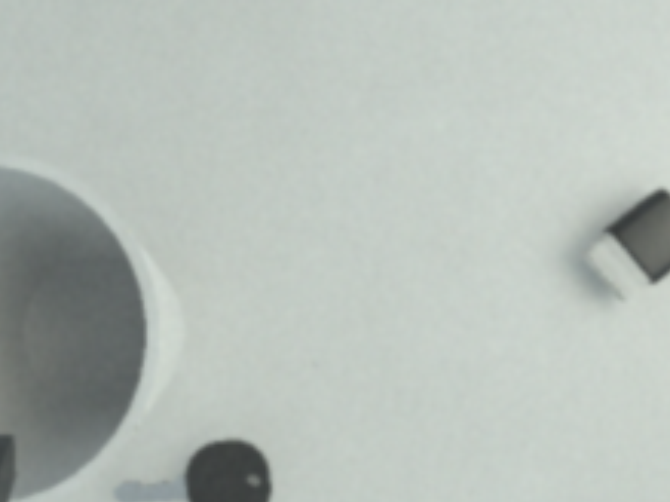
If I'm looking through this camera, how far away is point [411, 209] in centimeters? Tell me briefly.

I'd estimate 32.5 centimetres.

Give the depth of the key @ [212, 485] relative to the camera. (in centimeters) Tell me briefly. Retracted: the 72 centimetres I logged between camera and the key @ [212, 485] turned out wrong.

Its depth is about 31.4 centimetres.

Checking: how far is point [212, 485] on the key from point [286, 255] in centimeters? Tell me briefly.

Straight line: 7.9 centimetres.

